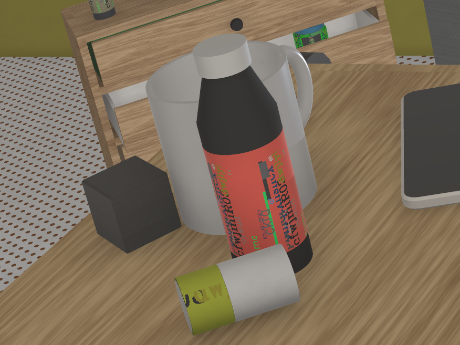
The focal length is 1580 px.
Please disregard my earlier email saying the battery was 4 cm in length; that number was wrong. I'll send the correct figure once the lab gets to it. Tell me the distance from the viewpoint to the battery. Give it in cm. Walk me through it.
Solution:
Actual size ≈ 6.3 cm
Endpoints: (181, 307), (293, 271)
Size in the image = sqrt((293 - 181)^2 + (307 - 271)^2) = 118 px
Distance from the camera = focal length * actual size / size in the image = 1580 * 6.3 / 118 = 84.4 cm
